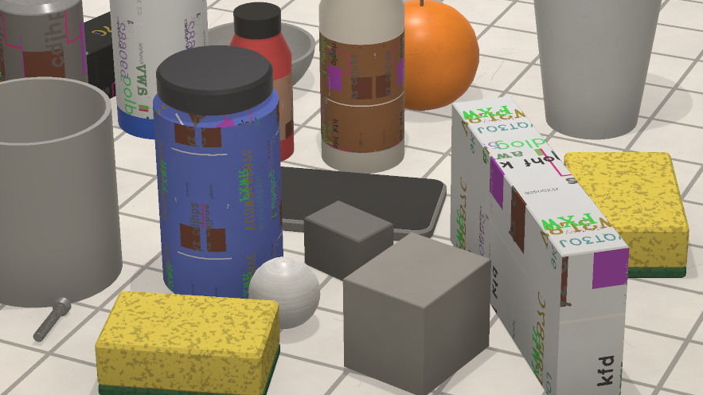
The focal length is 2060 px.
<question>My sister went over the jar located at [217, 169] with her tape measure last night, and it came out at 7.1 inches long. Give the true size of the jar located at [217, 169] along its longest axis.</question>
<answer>7.1 inches end to end.</answer>
